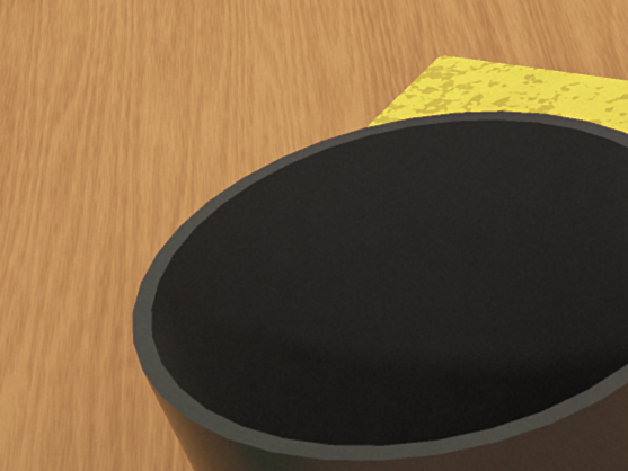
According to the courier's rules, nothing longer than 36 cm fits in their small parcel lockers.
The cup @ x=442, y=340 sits 36.6 cm from the camera.
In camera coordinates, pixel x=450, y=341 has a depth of 36.6 cm.
